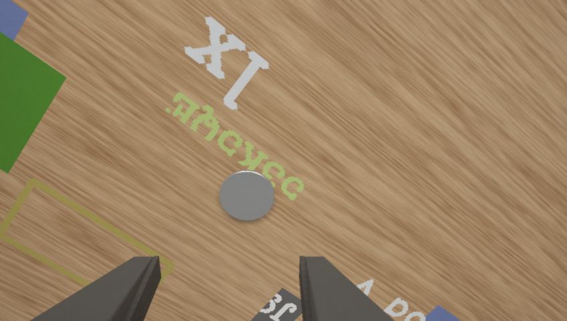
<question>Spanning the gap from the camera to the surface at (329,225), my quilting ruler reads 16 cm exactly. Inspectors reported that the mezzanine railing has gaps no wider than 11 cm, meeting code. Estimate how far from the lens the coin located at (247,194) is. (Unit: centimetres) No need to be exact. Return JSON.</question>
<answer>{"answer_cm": 15}</answer>
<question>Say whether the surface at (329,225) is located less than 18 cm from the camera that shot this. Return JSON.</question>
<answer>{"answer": true}</answer>
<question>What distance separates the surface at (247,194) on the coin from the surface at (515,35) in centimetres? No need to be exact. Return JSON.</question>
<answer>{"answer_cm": 11}</answer>
